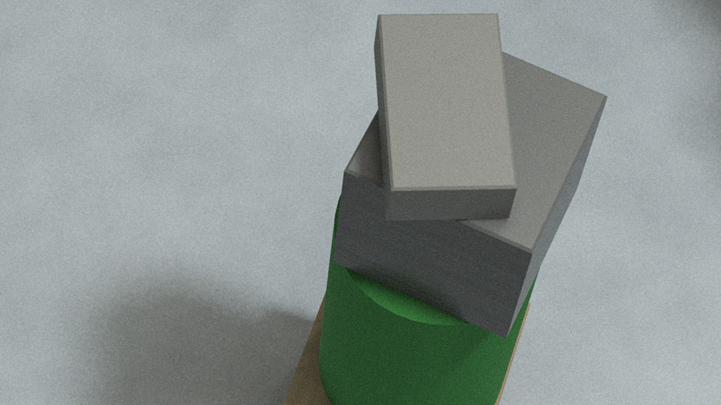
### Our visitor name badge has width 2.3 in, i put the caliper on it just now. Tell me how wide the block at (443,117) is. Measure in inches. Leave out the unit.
1

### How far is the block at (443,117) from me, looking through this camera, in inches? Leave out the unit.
15

